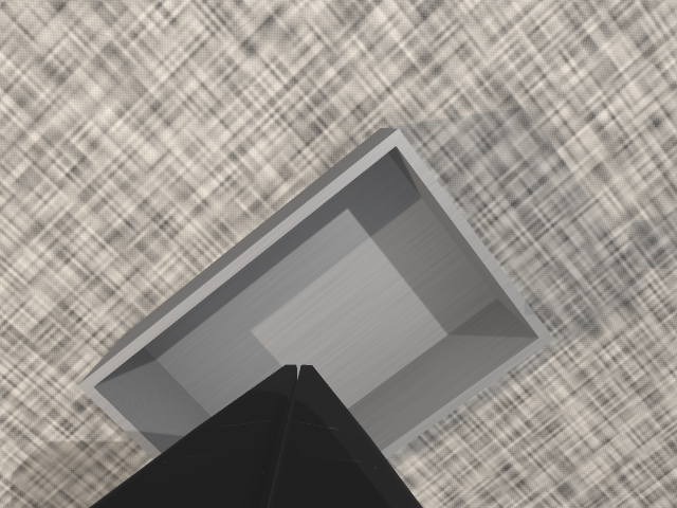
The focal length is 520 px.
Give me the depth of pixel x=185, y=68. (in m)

0.222

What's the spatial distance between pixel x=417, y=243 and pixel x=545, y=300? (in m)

0.071

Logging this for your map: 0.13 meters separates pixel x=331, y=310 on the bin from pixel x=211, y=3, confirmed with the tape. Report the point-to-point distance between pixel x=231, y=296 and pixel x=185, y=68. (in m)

0.093

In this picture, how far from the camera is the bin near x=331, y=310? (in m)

0.226

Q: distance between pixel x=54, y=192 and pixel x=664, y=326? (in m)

0.27

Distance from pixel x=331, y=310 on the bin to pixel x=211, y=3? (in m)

0.13

